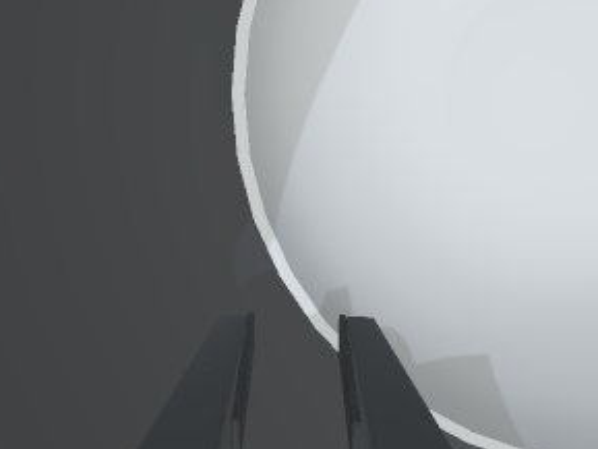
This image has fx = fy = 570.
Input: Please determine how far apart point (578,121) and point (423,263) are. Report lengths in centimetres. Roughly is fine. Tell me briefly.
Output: Approximately 6 centimeters.
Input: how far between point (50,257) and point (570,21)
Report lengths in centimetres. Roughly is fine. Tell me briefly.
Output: Around 18 centimeters.
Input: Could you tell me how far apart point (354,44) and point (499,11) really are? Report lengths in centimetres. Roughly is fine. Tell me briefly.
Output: Roughly 4 centimeters.
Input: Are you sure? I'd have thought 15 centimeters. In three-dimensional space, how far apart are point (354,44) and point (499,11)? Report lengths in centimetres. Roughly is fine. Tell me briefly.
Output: roughly 4 centimeters
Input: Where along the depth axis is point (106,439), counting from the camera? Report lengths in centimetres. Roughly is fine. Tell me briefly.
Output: 21 centimeters.
